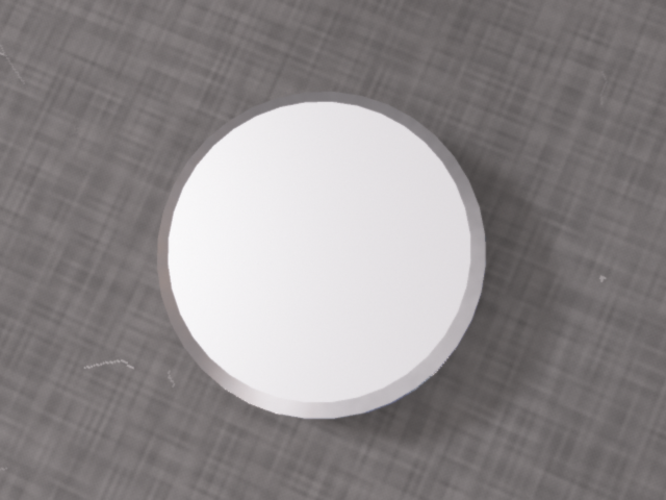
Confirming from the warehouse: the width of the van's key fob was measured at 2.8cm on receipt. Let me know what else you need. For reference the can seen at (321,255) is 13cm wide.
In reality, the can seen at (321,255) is 13cm wide.
